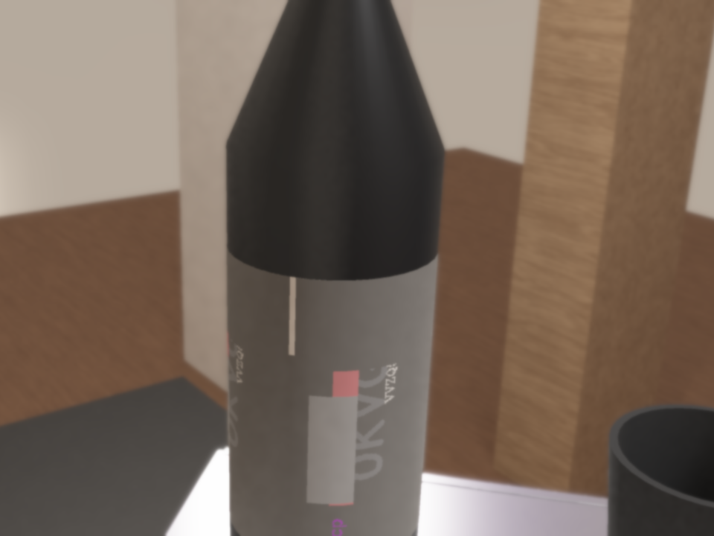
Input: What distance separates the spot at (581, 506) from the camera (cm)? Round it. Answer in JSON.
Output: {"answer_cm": 46}
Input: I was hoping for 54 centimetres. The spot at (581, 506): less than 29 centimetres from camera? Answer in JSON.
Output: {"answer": false}
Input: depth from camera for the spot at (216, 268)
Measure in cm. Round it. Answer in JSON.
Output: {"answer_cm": 301}
